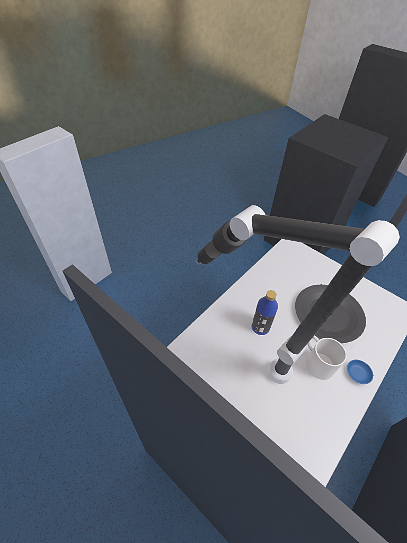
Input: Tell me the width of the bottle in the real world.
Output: 6.1 centimetres
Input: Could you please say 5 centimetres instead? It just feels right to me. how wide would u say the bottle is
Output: 6.1 centimetres
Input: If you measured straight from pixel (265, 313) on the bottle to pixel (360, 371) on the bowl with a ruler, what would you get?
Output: 35.5 centimetres
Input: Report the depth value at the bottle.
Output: 99.7 centimetres
